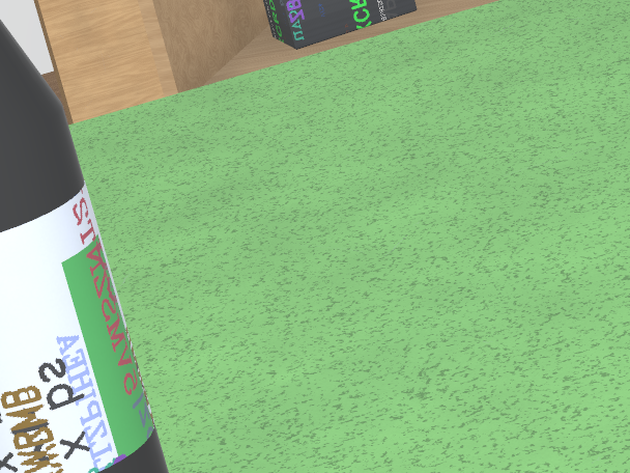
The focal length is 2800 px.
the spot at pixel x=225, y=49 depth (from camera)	209.2 centimetres.
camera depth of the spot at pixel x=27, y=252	76.5 centimetres.
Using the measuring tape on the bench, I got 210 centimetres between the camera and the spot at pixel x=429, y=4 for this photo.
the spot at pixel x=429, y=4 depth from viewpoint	210 centimetres.
